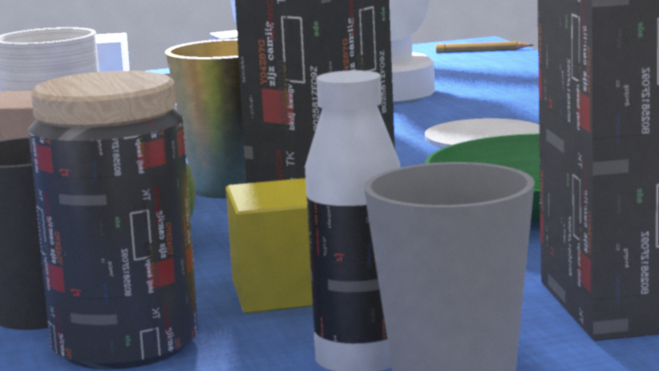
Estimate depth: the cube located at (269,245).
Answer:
73.4 cm.
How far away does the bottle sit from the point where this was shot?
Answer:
63.8 cm.
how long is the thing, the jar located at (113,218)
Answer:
14.8 cm.
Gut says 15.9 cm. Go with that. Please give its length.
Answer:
14.8 cm.
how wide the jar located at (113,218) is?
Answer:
7.3 cm.
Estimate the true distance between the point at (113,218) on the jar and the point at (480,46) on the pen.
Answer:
90.9 cm.
